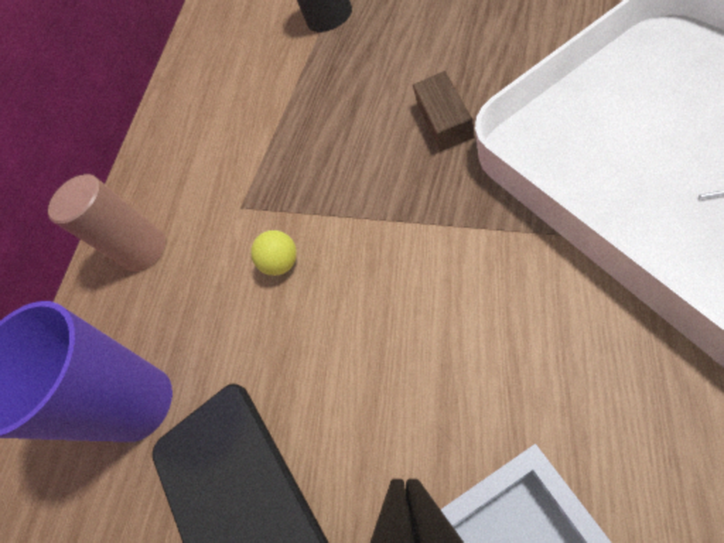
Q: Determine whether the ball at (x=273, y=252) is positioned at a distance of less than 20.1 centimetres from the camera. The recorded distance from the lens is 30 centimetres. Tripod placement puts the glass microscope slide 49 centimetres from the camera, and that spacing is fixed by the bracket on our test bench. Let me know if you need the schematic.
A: Nope.
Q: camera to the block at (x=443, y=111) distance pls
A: 32.3 centimetres.
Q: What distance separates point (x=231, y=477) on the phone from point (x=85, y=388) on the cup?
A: 9.1 centimetres.
